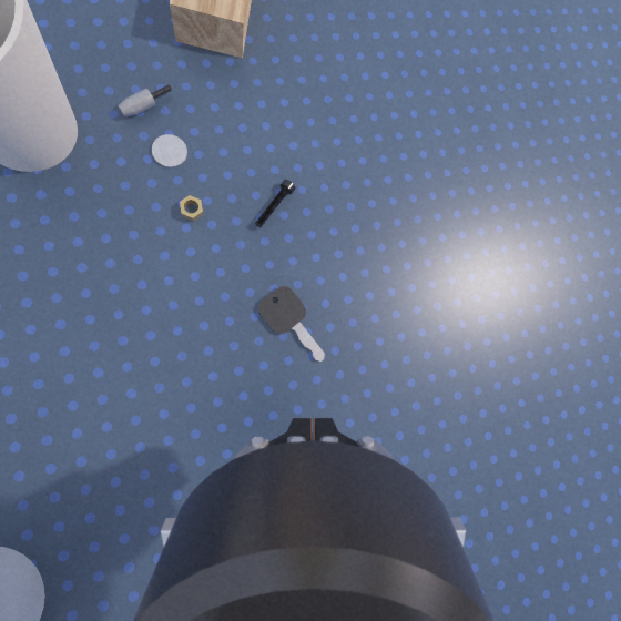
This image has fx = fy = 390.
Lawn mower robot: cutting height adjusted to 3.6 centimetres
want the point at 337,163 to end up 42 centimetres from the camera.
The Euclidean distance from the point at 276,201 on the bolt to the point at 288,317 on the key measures 7.6 centimetres.
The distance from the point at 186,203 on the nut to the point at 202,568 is 21.6 centimetres.
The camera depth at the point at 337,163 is 27.4 centimetres.
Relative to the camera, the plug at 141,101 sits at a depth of 24.3 centimetres.
